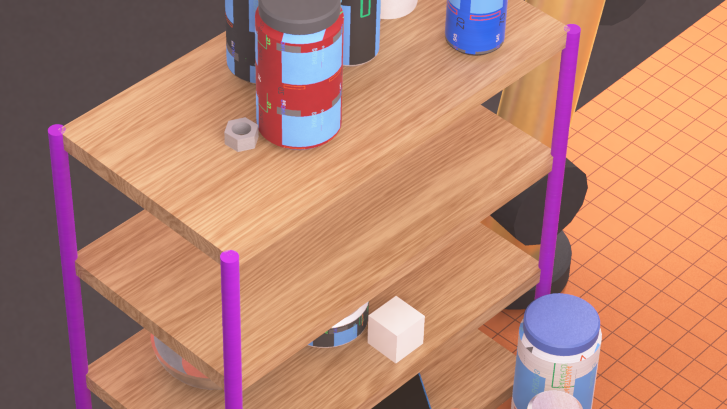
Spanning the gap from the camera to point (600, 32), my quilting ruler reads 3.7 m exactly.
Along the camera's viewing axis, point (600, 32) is 3.7 m out.
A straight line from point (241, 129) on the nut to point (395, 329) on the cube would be 0.3 m long.
